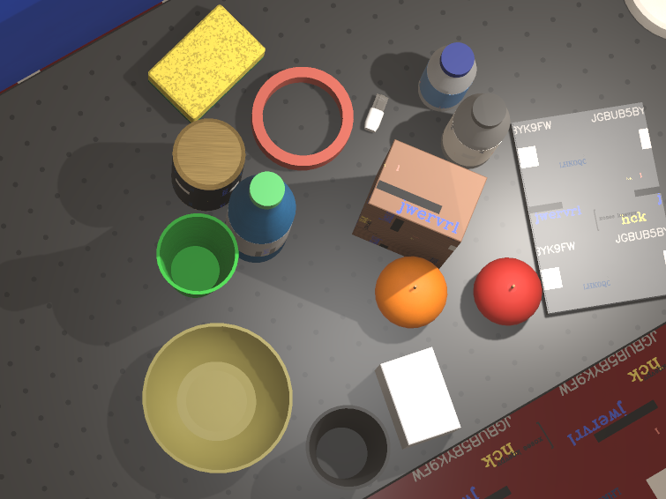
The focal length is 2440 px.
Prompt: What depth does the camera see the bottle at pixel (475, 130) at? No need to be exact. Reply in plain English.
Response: It's about 2.2 metres away.

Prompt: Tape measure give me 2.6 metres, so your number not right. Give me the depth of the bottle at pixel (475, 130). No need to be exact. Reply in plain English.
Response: That's 2.6 metres.

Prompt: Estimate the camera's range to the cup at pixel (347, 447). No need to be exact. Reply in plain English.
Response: The depth is 2.7 metres.

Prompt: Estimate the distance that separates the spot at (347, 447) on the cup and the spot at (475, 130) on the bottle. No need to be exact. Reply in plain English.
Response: It comes to 0.4 metres.

